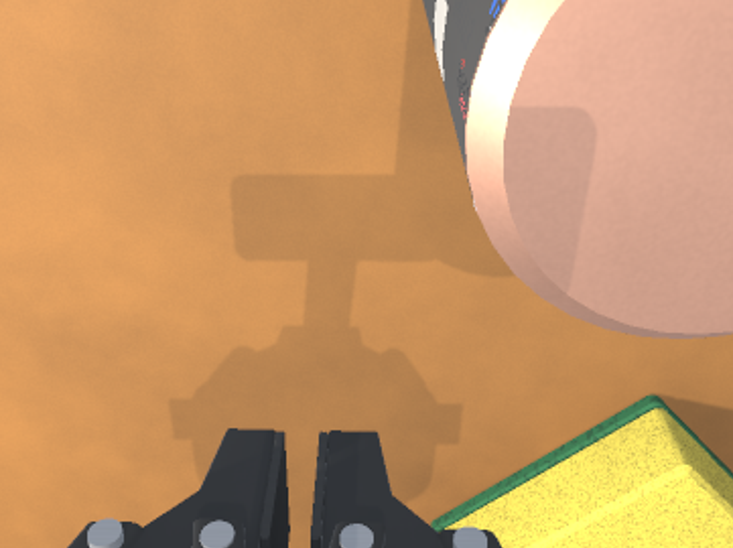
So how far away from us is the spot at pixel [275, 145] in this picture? 22.2 centimetres
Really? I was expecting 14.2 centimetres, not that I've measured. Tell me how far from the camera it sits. 22.2 centimetres
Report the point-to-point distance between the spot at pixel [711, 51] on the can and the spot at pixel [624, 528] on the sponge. 21.3 centimetres
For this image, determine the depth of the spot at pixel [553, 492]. 27.6 centimetres
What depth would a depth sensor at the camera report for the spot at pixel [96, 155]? 22.3 centimetres
